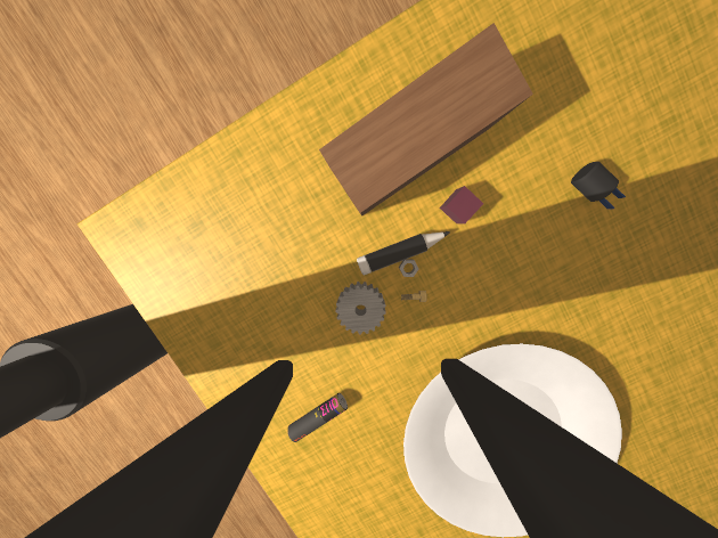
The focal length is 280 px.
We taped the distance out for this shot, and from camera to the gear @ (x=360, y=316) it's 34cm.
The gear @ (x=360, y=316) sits 34cm from the camera.
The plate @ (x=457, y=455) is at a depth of 39cm.
